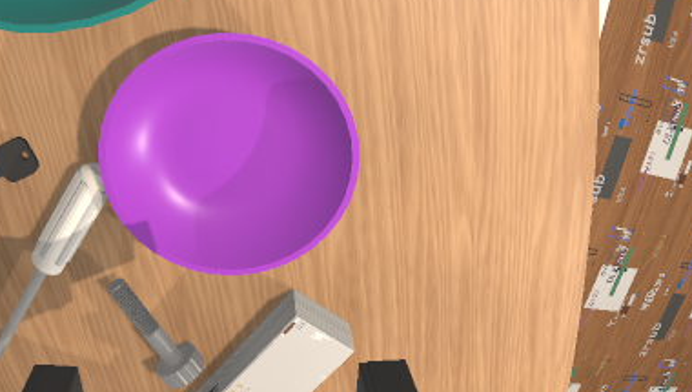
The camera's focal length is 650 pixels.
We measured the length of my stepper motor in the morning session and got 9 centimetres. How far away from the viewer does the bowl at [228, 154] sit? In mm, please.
278
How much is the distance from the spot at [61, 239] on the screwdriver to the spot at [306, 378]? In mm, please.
136
